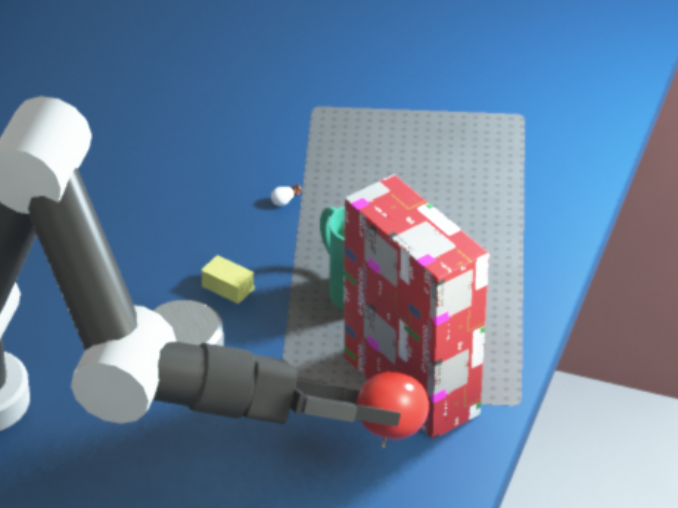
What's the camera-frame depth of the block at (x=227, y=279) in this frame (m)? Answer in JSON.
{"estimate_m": 2.67}
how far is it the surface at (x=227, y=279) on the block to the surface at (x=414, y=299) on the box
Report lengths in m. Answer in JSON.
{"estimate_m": 0.31}
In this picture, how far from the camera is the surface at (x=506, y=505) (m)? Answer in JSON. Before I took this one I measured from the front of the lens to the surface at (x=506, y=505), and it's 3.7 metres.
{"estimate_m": 3.7}
